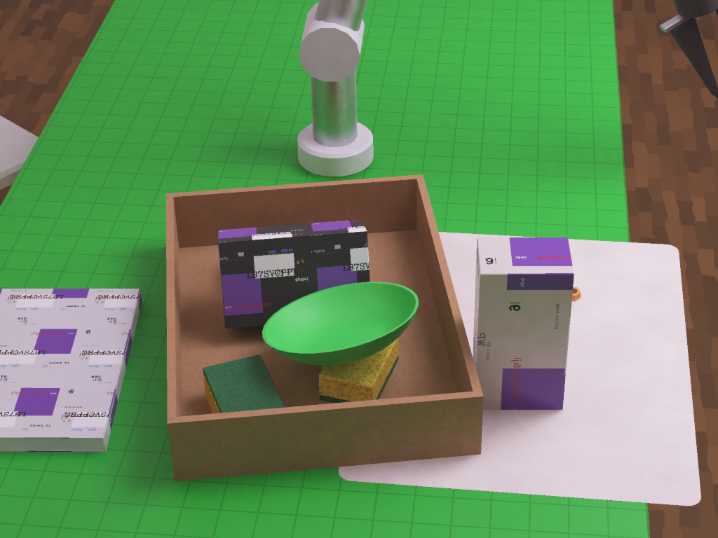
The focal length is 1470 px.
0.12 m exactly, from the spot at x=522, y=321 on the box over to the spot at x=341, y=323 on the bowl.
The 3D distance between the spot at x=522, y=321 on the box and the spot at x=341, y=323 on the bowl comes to 0.12 m.
